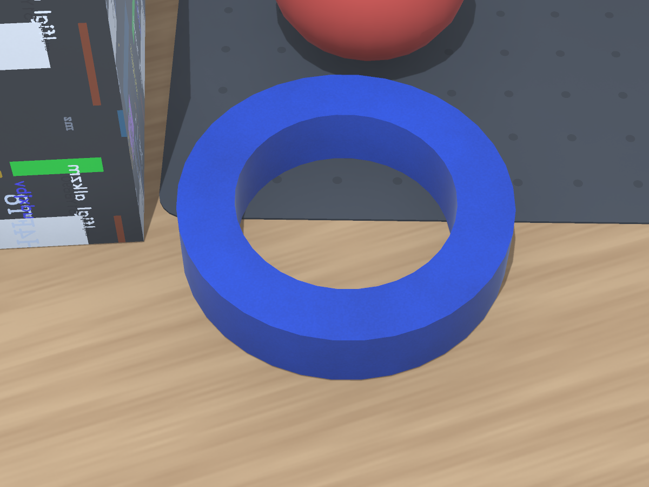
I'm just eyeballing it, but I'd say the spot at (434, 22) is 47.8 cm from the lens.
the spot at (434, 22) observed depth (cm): 49.7
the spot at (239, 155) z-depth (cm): 47
